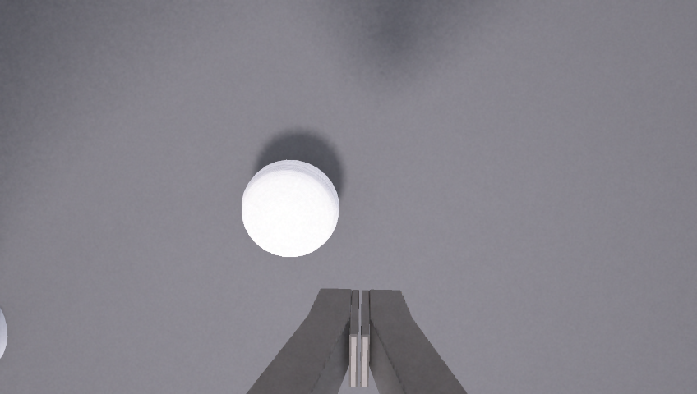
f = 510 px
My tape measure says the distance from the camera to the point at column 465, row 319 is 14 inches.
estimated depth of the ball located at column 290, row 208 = 10.9 inches
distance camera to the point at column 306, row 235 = 11.1 inches
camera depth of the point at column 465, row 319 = 14 inches
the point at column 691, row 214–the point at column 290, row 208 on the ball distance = 10.3 inches
